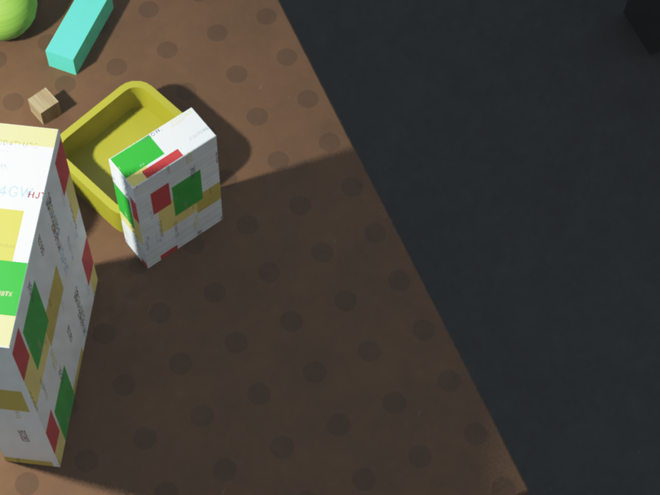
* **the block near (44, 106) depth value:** 1.51 m
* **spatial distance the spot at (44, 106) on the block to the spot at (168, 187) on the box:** 0.24 m
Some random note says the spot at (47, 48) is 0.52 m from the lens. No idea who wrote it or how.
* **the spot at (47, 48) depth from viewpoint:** 1.54 m
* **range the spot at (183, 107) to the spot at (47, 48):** 0.16 m
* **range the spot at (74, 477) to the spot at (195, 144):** 0.33 m
